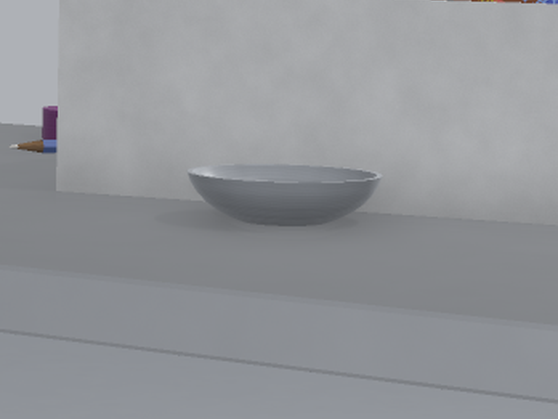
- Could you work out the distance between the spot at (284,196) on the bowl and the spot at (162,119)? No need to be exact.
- 17 centimeters.
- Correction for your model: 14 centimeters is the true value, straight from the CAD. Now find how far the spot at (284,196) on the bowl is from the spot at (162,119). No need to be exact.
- 14 centimeters.
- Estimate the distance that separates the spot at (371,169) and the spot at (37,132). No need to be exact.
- 49 centimeters.
